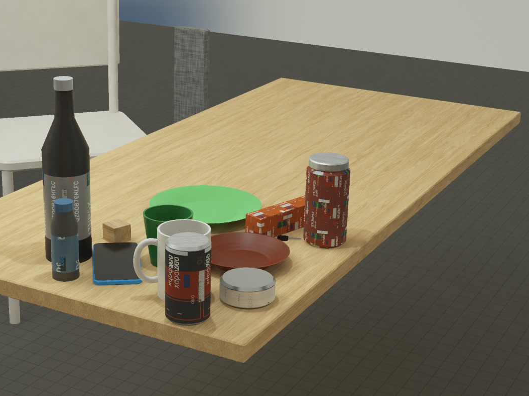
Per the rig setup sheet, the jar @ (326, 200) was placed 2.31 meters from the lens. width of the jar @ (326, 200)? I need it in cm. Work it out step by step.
Depth ≈ 231.0 cm, as given
Edges: (305, 199), (348, 201)
Span in pixels = sqrt((348 - 305)^2 + (201 - 199)^2) = 43 px
Focal length ≈ 1060 px
Actual span = depth * span in pixels / focal length = 231.0 * 43 / 1060 = 9.4 cm
